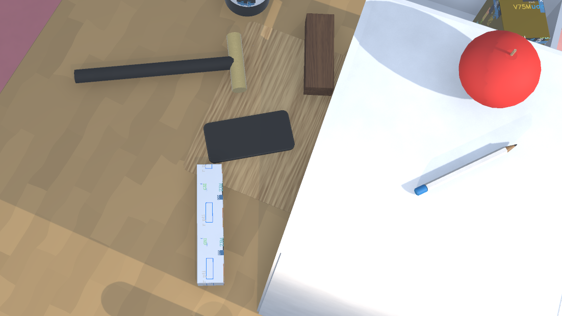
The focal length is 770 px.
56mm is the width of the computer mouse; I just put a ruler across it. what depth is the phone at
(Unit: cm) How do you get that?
Real span: about 7.4 cm
Edges: (245, 116), (252, 156)
Apparent span = sqrt((252 - 245)^2 + (156 - 116)^2) = 41 px
Depth = focal length * real span / apparent span = 770 * 7.4 / 41 = 139.0 cm
